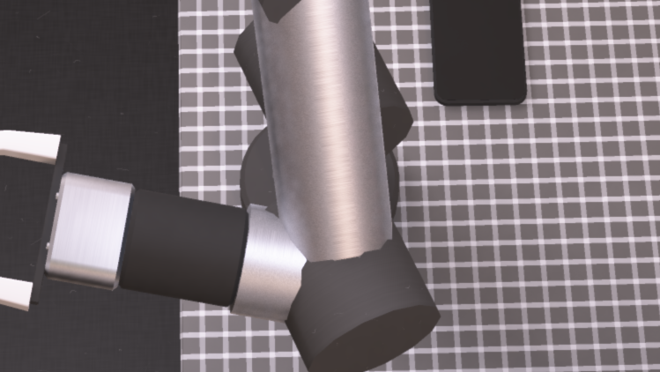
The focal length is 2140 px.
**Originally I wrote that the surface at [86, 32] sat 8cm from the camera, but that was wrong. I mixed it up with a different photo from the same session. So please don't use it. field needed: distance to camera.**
257cm.

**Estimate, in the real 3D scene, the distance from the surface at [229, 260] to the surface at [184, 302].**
30cm.

